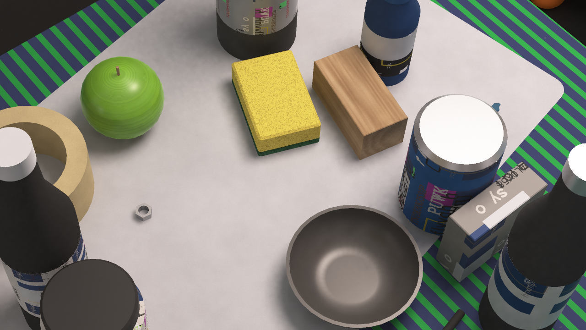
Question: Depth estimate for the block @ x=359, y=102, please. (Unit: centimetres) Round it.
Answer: 93 centimetres.

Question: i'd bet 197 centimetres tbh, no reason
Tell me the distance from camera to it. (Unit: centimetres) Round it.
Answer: 93 centimetres.

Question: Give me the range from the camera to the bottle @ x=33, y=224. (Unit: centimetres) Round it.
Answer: 71 centimetres.

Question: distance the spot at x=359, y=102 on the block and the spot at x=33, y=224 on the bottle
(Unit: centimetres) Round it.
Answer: 33 centimetres.

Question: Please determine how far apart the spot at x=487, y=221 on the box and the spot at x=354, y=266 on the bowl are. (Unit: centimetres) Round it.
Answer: 12 centimetres.

